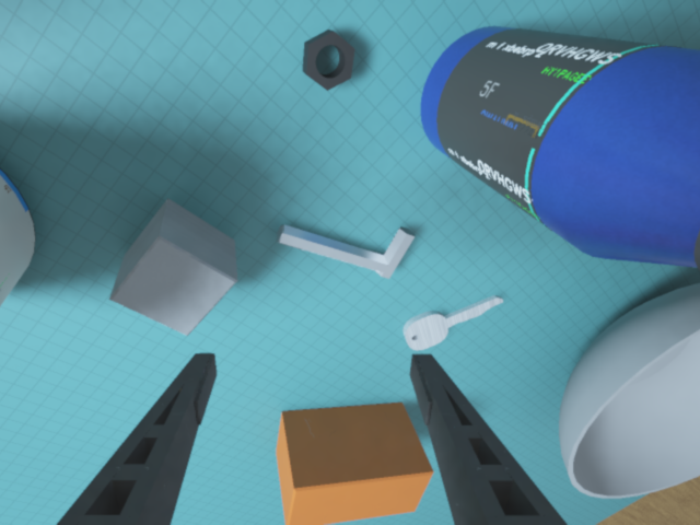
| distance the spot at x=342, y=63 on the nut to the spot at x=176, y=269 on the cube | 92 mm |
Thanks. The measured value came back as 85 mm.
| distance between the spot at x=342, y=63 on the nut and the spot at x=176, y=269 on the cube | 85 mm |
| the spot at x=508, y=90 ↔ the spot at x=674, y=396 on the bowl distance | 292 mm |
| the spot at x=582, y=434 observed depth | 218 mm |
